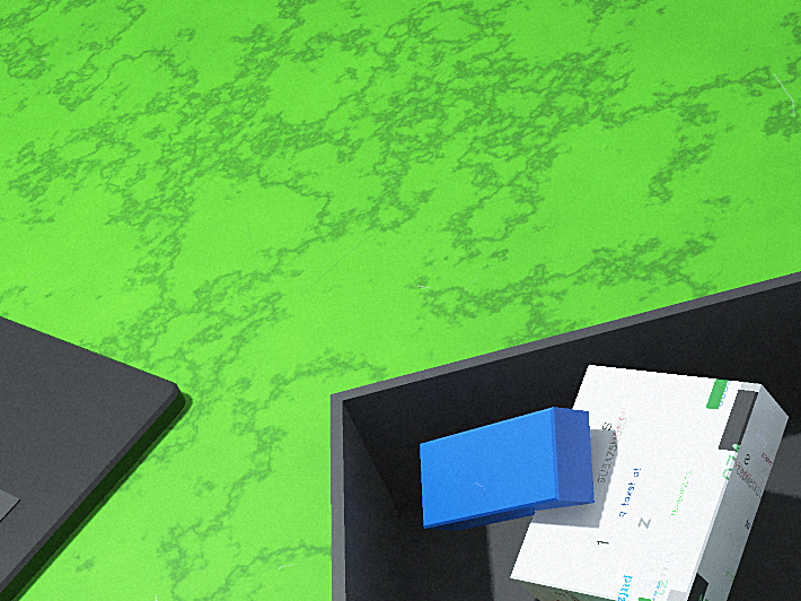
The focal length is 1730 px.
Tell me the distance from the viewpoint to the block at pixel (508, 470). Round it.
61 centimeters
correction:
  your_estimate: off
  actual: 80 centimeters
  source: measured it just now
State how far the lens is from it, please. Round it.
80 centimeters
